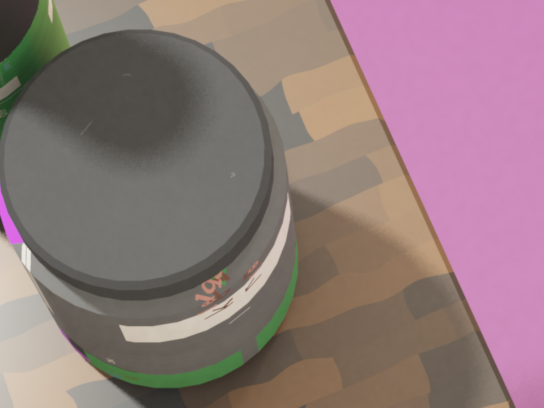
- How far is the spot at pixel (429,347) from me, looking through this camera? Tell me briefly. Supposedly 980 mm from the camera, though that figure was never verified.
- The depth is 695 mm.
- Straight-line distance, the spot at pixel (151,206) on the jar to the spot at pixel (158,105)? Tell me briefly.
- Roughly 29 mm in a straight line.
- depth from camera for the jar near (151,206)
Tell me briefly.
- Roughly 594 mm.
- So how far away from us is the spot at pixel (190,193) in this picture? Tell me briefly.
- 594 mm, roughly.
